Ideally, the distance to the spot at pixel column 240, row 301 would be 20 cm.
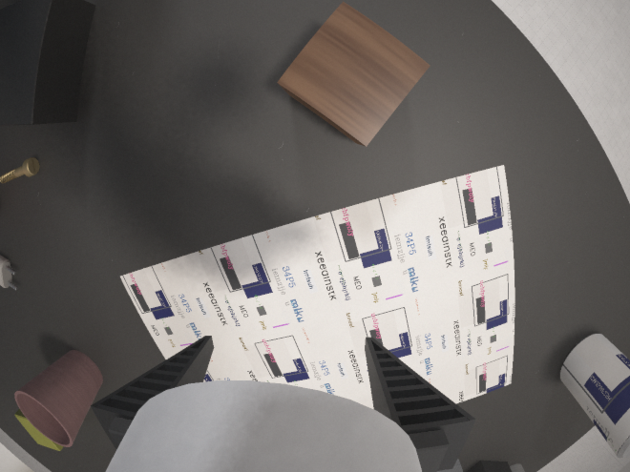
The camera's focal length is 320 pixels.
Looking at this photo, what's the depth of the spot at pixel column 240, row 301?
22.6 cm.
